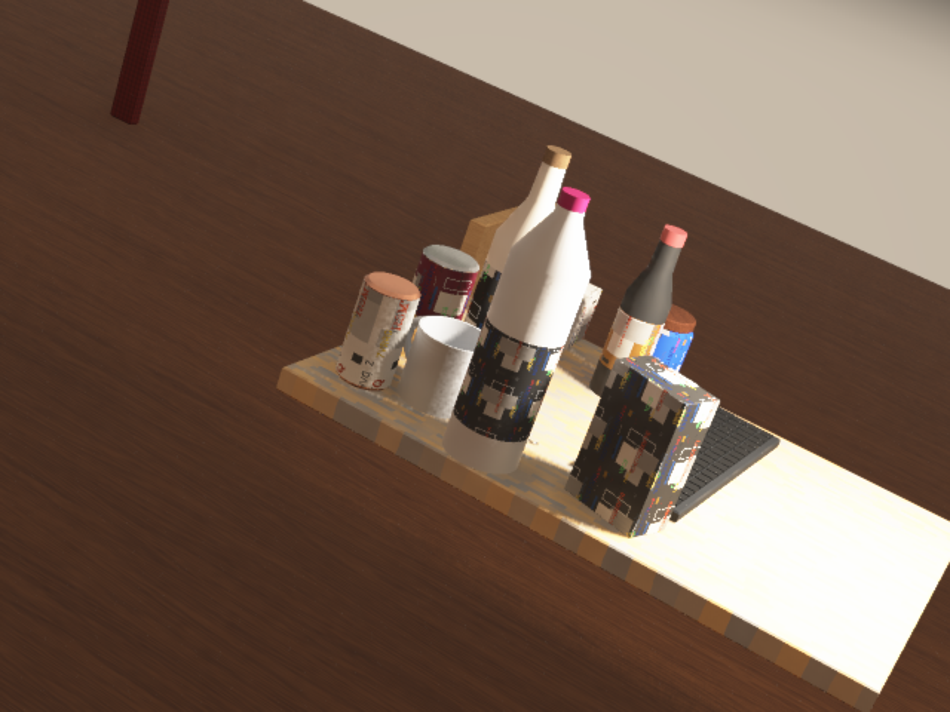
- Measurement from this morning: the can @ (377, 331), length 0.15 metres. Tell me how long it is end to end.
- The span of the can @ (377, 331) along its longest direction is 0.15 metres.
